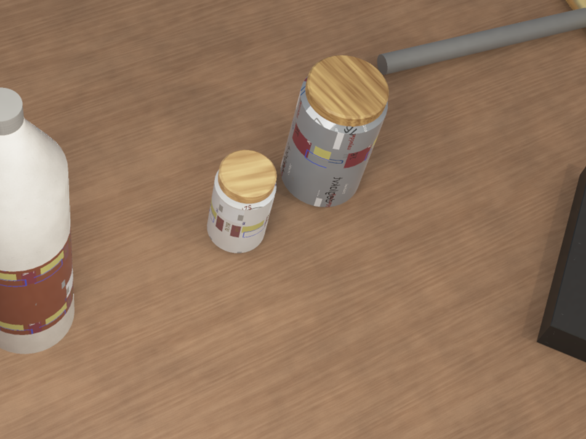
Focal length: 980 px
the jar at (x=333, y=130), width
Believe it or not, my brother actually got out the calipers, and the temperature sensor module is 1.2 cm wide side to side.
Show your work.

Distance from the camera ≈ 97.2 cm
Edge pixels: (293, 117), (373, 144)
Apparent span = √((373 - 293)² + (144 - 117)²) = 84 px
Actual span = distance from the camera · apparent span / focal length = 97.2 · 84 / 980 = 8.3 cm
